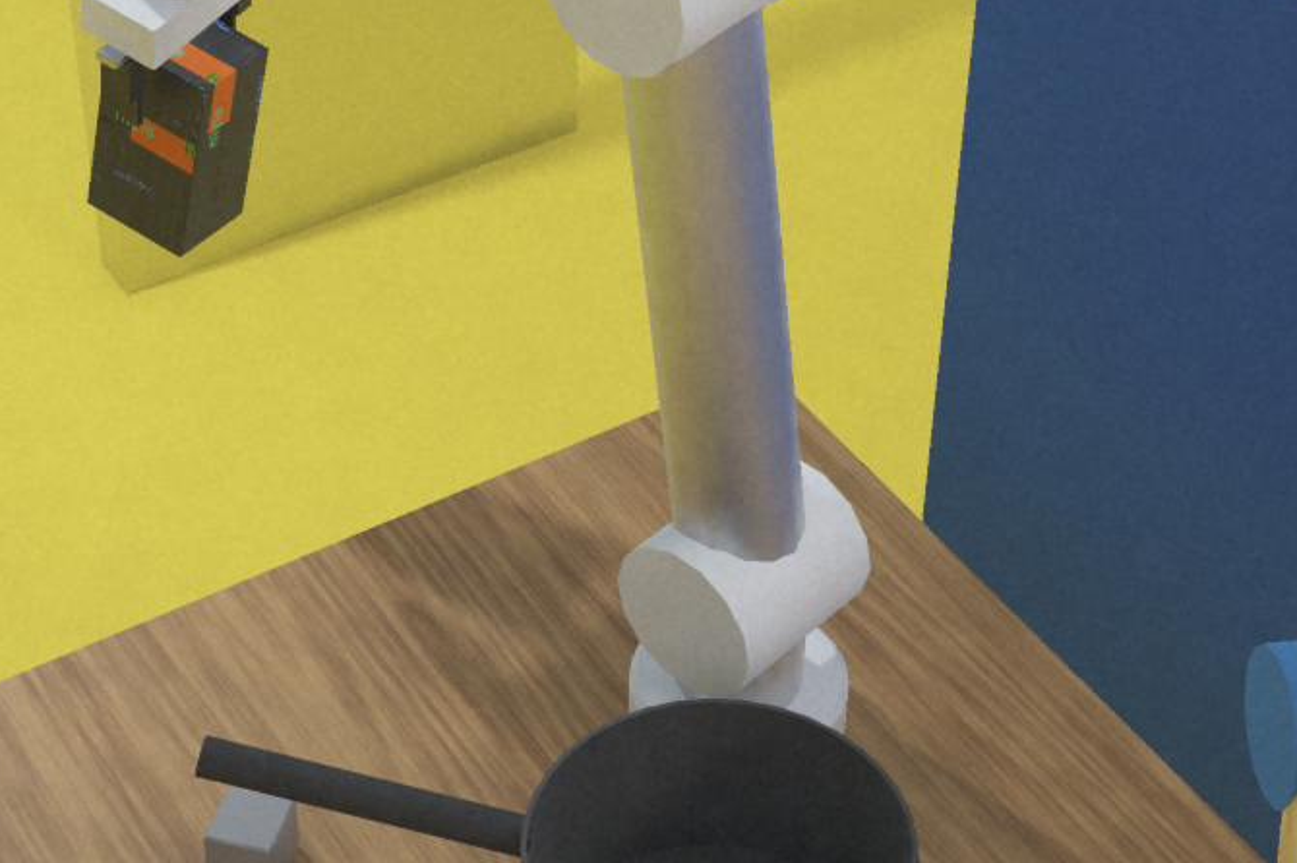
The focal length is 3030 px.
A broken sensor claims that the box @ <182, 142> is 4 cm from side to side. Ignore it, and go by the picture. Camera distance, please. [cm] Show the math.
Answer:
Physical size ≈ 9.5 cm
Edge pixels: (98, 122), (252, 147)
Apparent size = √((252 - 98)² + (147 - 122)²) = 156 px
Distance from the camera = focal length · physical size / apparent size = 3030 · 9.5 / 156 = 184.5 cm
